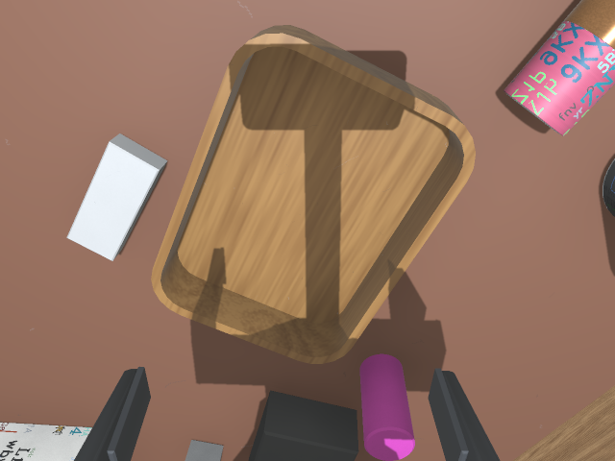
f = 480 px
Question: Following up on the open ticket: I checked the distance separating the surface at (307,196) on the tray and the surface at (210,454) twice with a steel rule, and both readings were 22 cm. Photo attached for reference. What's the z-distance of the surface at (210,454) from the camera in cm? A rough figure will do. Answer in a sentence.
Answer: That's 35 cm.

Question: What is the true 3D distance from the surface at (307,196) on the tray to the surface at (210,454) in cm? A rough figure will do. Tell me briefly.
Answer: From what you told me, 22 cm.

